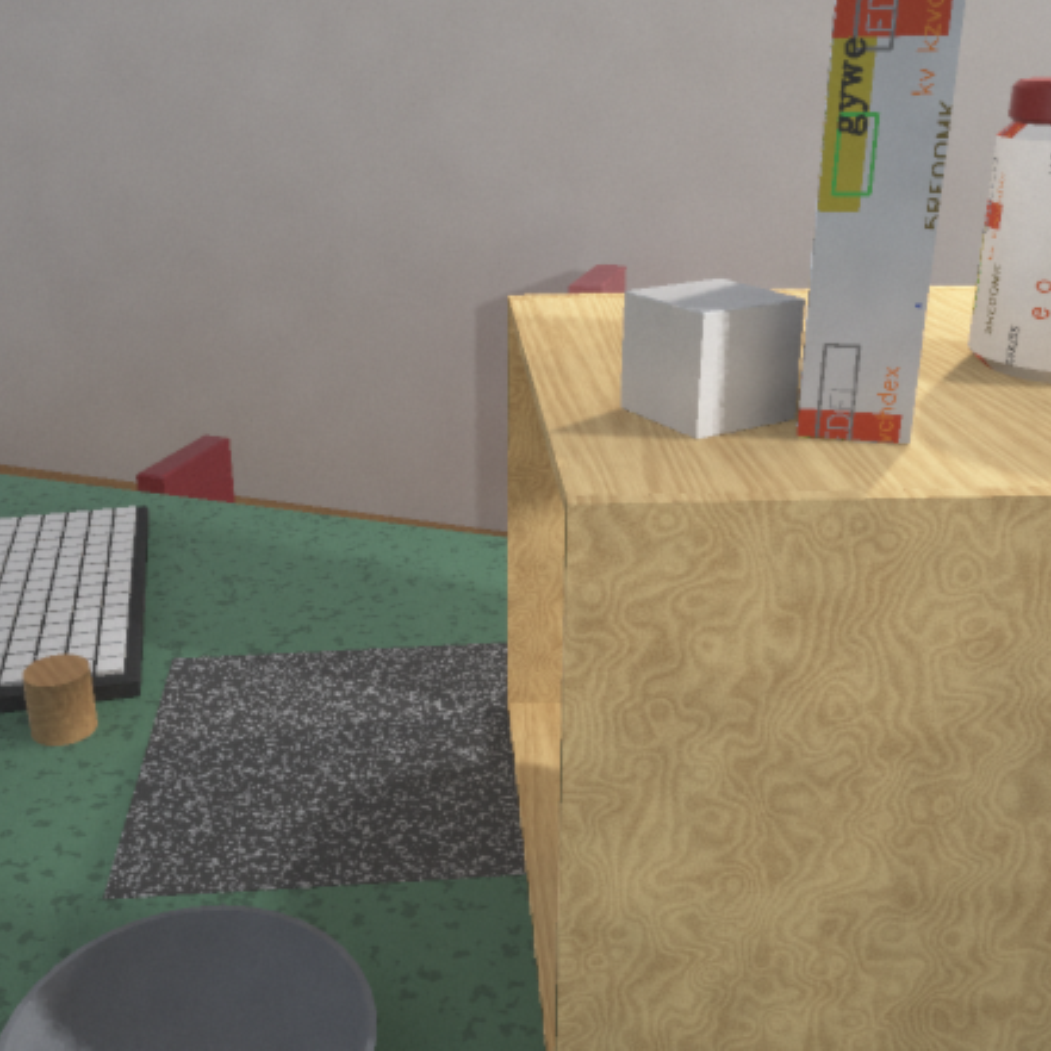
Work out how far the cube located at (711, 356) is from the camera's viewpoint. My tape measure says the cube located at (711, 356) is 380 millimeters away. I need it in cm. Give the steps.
Depth = 38.0 cm (your figure)
There's nothing to calculate: the depth is 38.0 cm.
